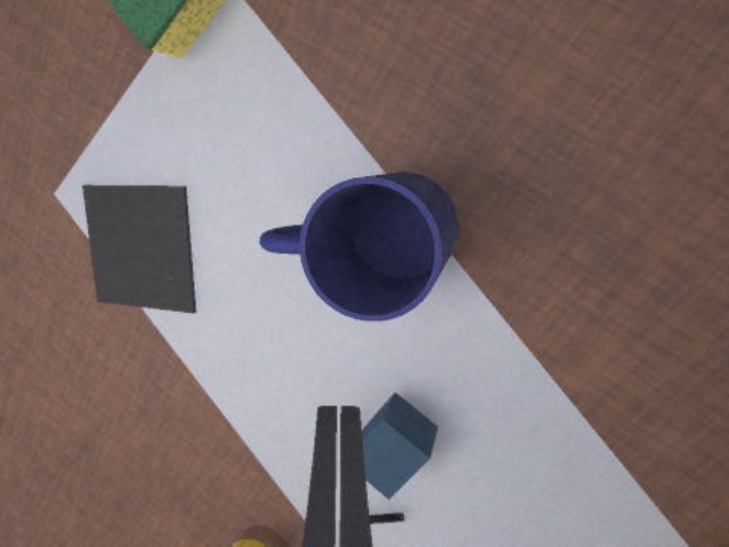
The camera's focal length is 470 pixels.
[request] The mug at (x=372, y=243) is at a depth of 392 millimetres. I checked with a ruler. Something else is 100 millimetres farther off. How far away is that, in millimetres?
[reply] It works out to 492 millimetres.
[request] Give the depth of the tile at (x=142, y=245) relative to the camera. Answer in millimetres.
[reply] The depth is 460 millimetres.
